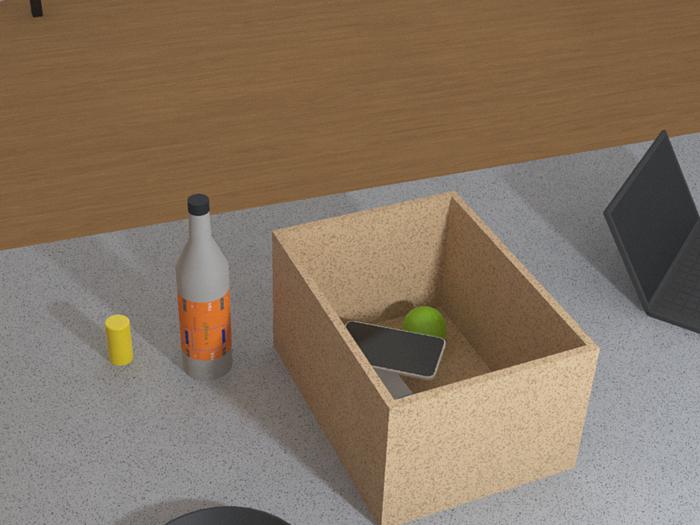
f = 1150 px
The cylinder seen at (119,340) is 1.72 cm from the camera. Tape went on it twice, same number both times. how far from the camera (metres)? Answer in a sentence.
I think there's been a mix-up: it looks like 1.72 meters, not 1.72 cm.

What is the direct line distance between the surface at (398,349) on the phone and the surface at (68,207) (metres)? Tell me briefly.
Roughly 1.78 meters.

